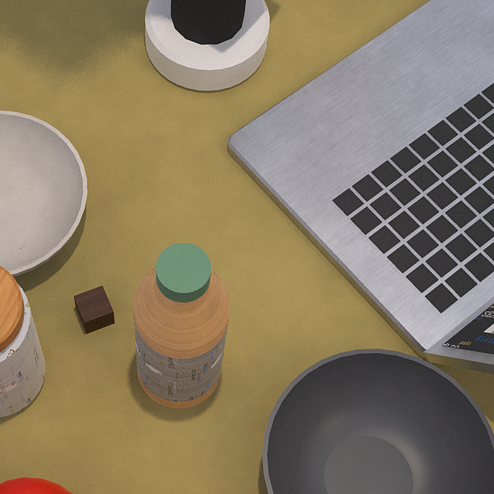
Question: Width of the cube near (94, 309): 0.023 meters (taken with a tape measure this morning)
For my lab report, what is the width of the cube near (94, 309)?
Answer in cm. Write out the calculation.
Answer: True size = 2.3 cm, as given
No estimate is needed, so the answer is 2.3 cm.
